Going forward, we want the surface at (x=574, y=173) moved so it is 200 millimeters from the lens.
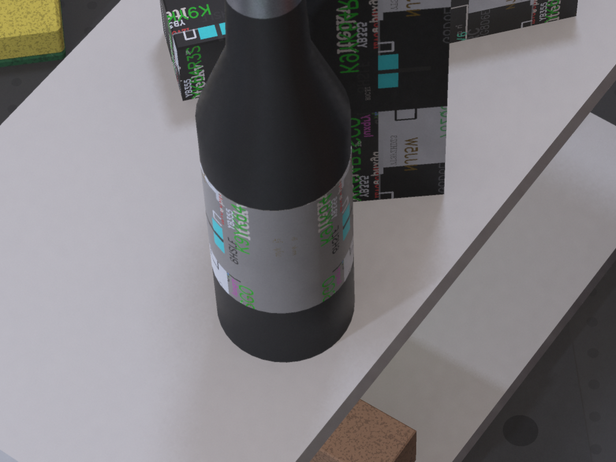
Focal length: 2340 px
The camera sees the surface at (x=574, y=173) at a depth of 1285 millimeters.
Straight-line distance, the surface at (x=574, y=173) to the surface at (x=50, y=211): 354 millimeters.
